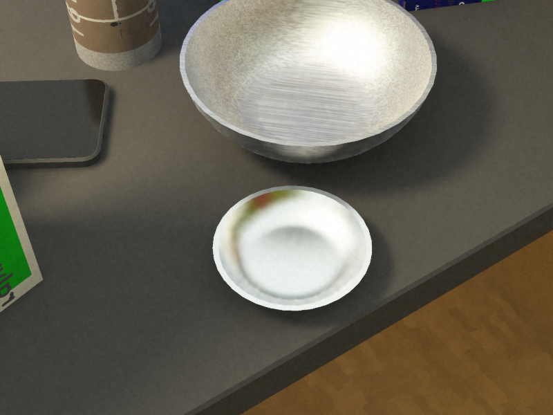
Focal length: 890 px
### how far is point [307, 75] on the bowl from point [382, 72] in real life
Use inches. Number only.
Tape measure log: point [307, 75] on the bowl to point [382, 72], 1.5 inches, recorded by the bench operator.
1.5

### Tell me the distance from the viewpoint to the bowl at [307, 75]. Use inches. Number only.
17.8

